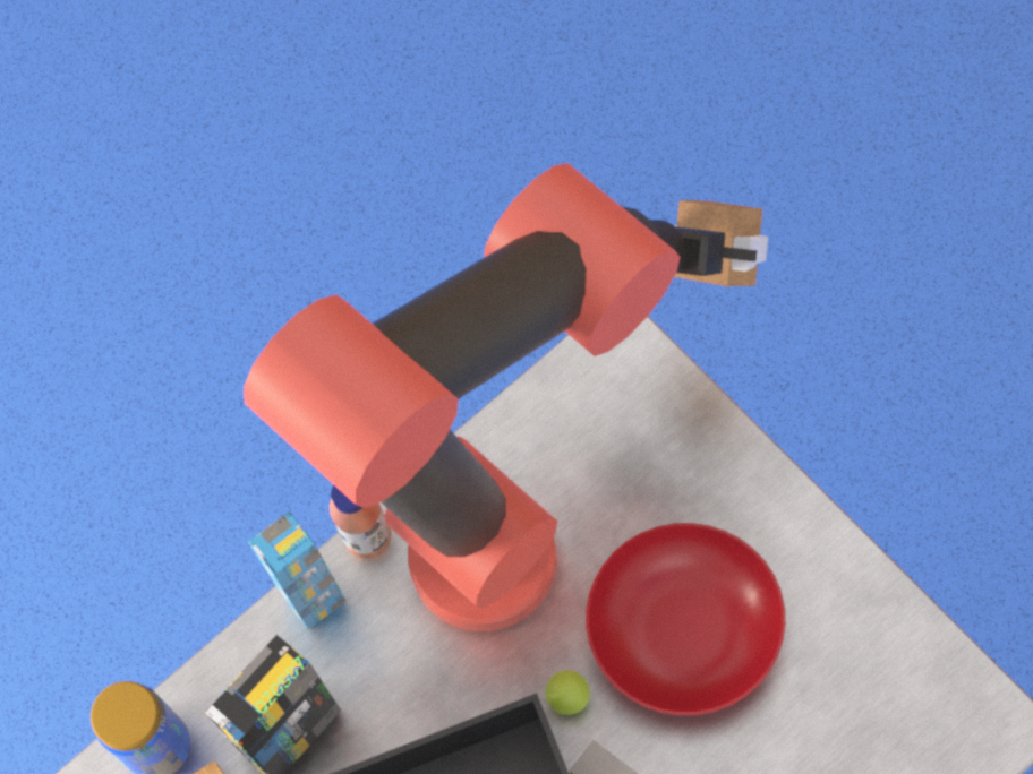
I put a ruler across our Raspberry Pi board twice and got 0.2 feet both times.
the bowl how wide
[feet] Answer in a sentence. I'd put it at 0.6 feet.
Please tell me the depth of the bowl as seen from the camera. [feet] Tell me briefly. Close to 7.2 feet.
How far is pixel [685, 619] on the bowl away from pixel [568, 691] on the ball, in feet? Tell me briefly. Around 0.4 feet, point to point.
